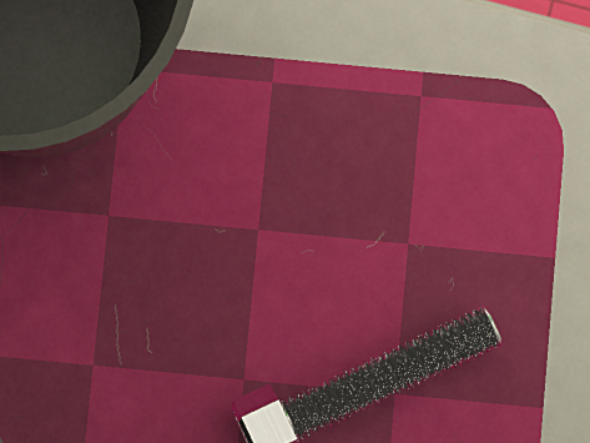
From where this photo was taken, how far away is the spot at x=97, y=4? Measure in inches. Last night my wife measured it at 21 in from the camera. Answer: 21 in
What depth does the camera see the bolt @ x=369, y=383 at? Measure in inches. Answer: 20.4 in
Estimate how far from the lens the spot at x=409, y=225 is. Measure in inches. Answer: 20.9 in
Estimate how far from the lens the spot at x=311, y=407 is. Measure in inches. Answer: 20.4 in
